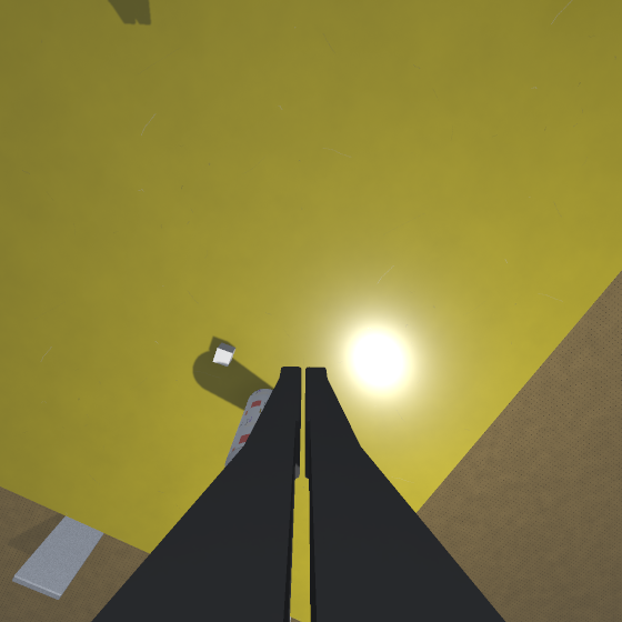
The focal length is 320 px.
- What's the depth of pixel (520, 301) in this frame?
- 429 millimeters
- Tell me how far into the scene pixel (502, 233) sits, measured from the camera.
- 408 millimeters
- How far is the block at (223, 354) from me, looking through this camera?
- 424 millimeters
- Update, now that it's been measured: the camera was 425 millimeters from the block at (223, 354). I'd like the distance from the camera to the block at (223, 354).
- 425 millimeters
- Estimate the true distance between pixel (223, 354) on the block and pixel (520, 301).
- 402 millimeters
